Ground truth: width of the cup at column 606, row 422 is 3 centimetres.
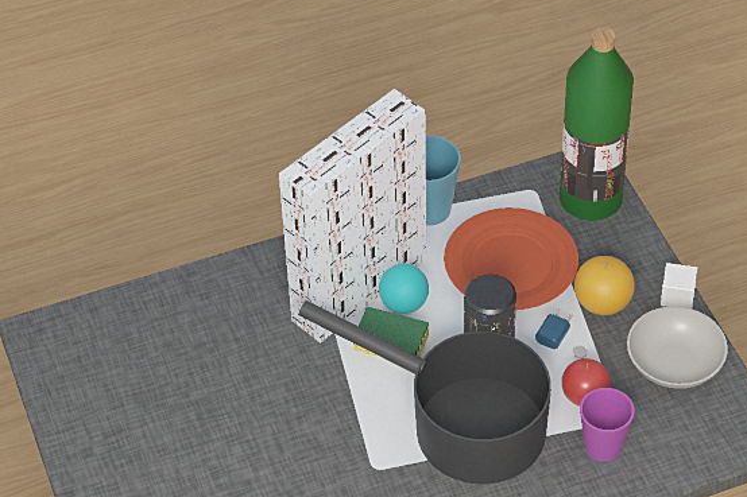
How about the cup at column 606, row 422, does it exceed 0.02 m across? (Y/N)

Y

